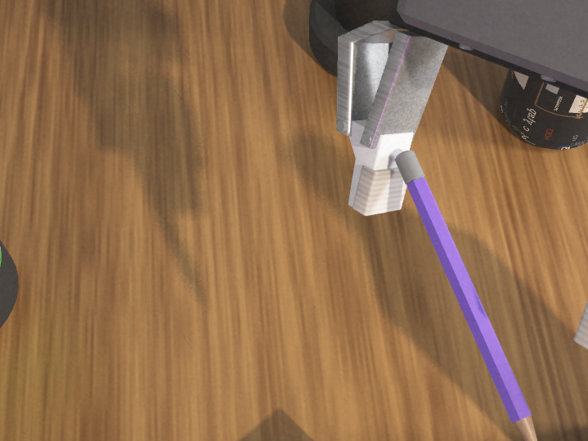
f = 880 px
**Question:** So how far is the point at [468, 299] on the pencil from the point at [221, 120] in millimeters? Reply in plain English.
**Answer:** 352 mm

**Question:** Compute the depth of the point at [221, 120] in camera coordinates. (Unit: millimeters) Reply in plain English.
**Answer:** I'd say 648 mm.

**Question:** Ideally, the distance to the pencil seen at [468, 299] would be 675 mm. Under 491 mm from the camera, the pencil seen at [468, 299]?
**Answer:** yes

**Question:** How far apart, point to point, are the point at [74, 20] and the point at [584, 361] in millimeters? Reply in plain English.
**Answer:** Straight line: 453 mm.

